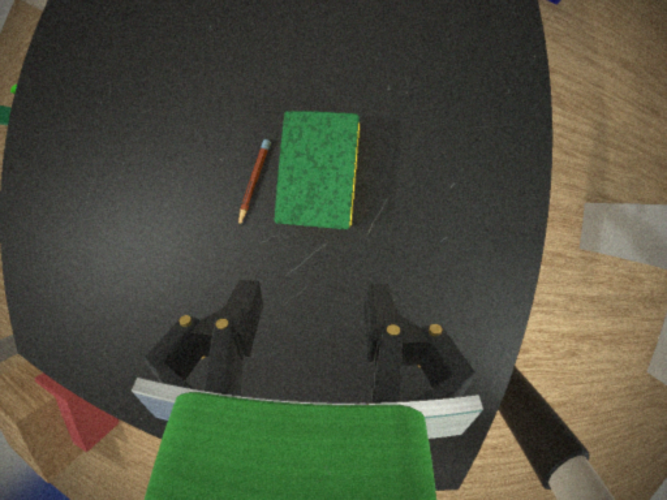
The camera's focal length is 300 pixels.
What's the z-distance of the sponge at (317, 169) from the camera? 9.1 inches
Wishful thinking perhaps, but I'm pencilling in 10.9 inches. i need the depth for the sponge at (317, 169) 9.1 inches
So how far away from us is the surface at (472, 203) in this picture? 10.2 inches
